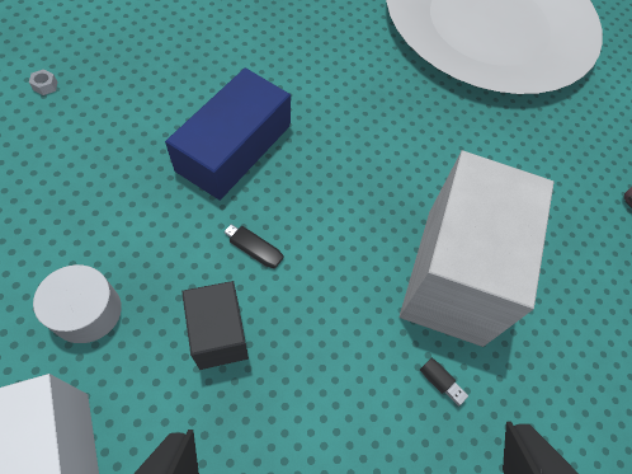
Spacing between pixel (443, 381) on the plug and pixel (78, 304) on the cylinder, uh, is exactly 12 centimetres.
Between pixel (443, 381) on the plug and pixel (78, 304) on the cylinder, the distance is 12 centimetres.
